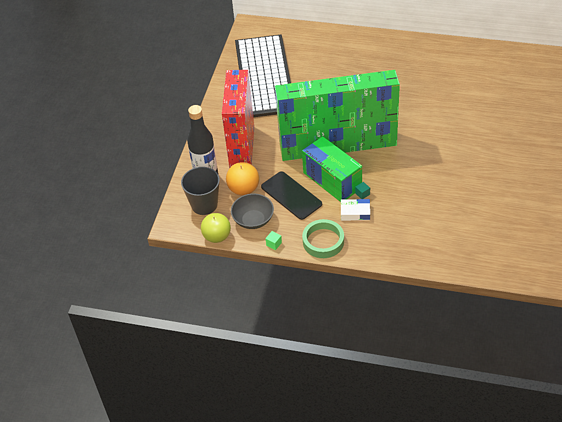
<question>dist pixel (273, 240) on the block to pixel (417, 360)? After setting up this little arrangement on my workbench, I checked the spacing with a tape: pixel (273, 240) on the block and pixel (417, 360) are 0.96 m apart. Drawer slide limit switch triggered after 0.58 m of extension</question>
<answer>0.96 m</answer>
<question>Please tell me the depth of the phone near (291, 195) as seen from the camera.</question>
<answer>around 2.74 m</answer>
